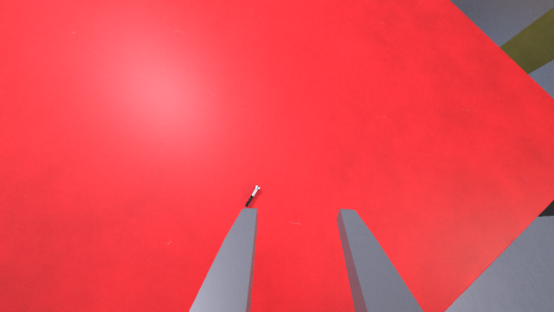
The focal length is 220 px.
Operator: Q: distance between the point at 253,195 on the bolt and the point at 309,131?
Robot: 87 millimeters
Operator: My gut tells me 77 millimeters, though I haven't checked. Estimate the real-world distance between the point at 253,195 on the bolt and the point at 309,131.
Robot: 87 millimeters
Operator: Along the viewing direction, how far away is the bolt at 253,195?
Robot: 192 millimeters
